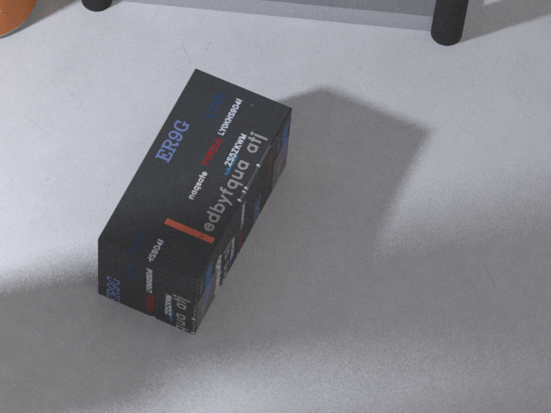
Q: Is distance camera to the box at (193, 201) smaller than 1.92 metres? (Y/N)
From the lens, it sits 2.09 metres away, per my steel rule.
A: N
